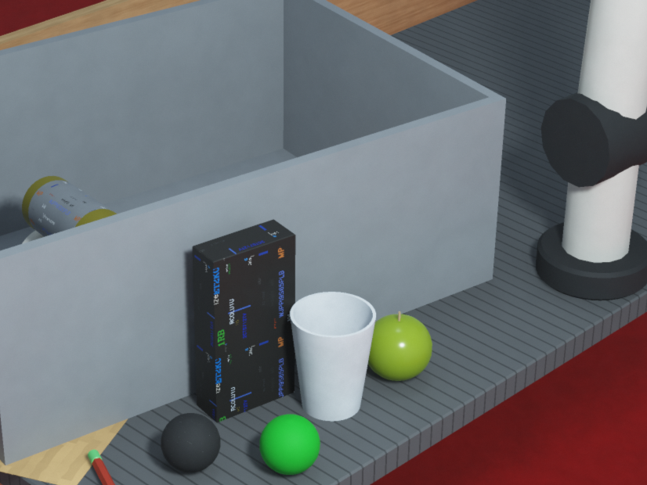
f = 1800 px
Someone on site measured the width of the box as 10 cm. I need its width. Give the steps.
True size: about 10.0 cm (as stated)
No estimate is needed, so the answer is 10.0 cm.
